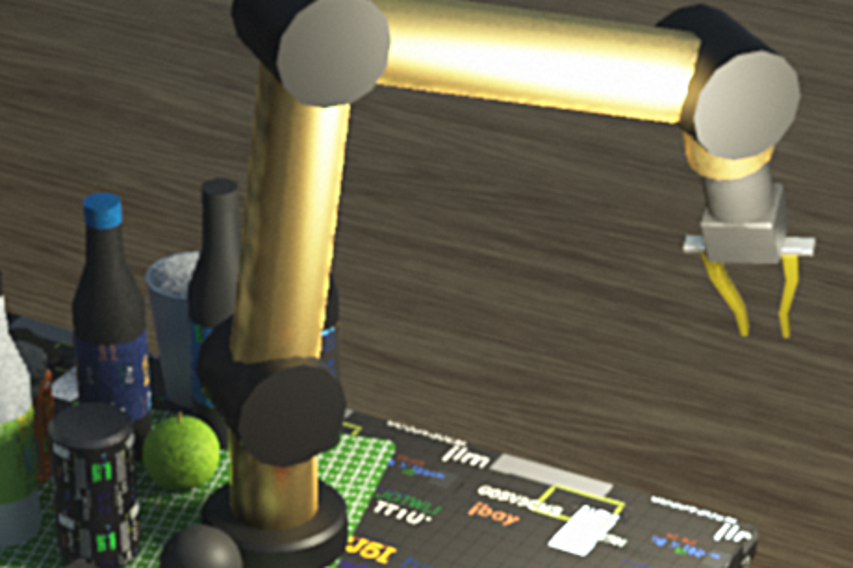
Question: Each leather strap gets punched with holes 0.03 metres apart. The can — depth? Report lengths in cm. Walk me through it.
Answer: Actual span ≈ 6.3 cm
Edge pixels: (54, 489), (135, 484)
Span in pixels = sqrt((135 - 54)^2 + (489 - 484)^2) = 81 px
Focal length ≈ 3080 px
Distance = focal length * actual span / span in pixels = 3080 * 6.3 / 81 = 239.6 cm
